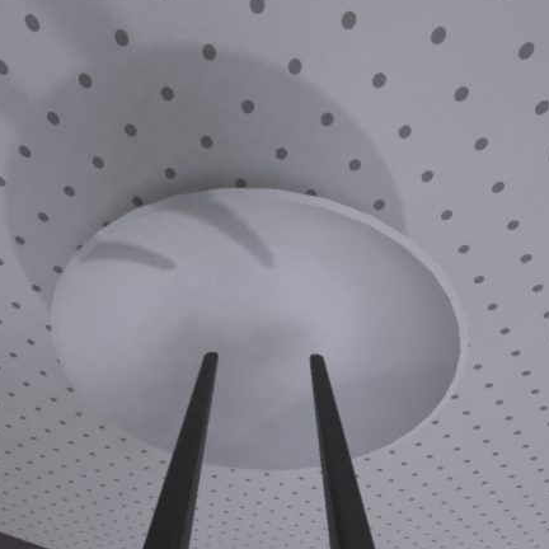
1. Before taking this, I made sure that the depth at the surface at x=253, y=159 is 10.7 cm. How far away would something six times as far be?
64.2 cm
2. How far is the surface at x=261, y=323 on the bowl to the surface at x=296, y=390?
about 4.7 cm
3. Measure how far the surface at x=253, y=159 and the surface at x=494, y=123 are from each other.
about 7.1 cm
